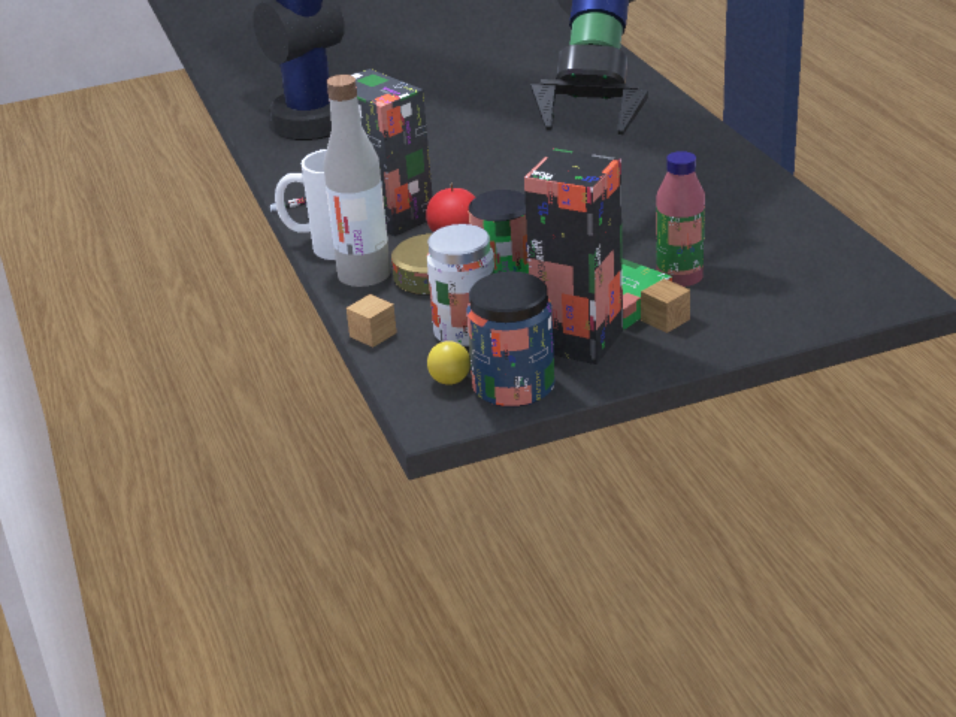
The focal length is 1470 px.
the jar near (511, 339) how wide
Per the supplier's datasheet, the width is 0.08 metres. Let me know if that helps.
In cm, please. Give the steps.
Real span = 8.0 cm (your figure)
There's nothing to calculate: the width is 8.0 cm.
